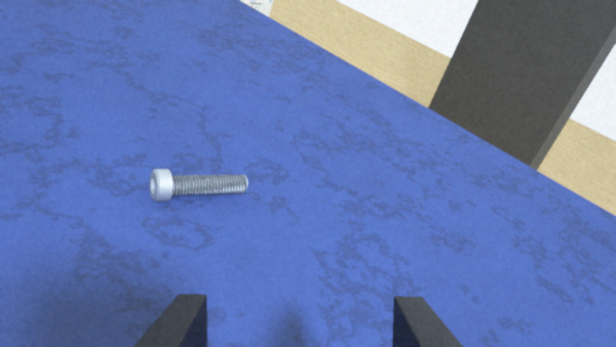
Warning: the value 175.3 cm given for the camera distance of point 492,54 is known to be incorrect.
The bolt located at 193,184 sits 24.9 cm from the camera.
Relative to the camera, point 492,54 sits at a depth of 221.1 cm.
